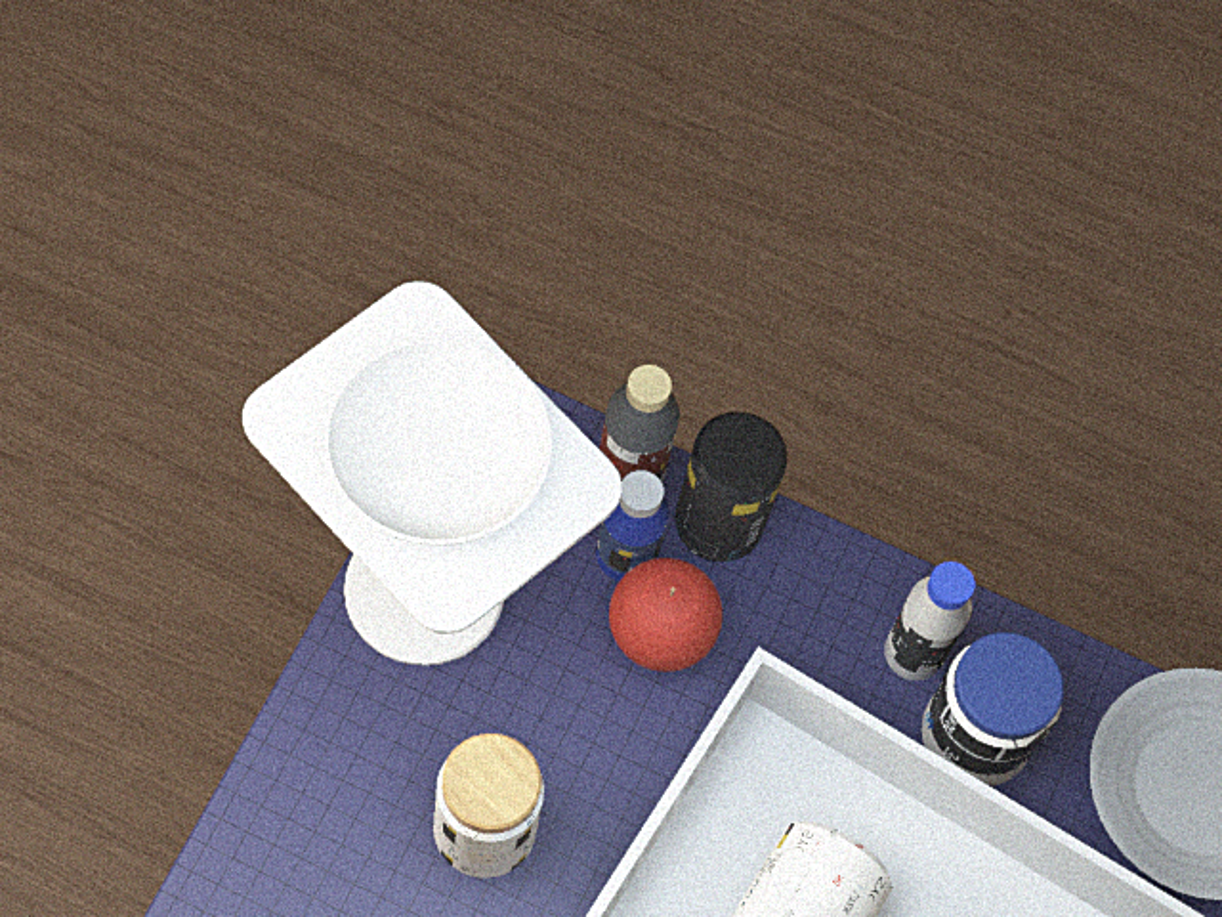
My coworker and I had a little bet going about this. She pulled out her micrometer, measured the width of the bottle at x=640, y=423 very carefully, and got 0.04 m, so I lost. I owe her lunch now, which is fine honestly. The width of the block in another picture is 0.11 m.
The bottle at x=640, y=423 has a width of 0.04 m.
